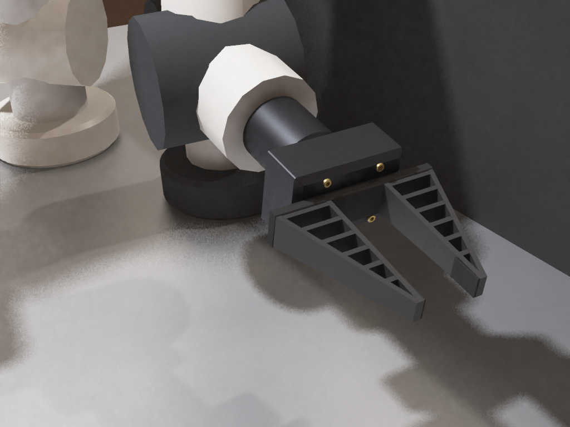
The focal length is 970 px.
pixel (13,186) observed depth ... 84.9 cm
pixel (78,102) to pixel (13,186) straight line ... 10 cm
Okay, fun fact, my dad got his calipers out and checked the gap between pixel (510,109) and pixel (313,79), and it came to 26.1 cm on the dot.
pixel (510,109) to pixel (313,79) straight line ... 26.1 cm
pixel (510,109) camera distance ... 69.9 cm
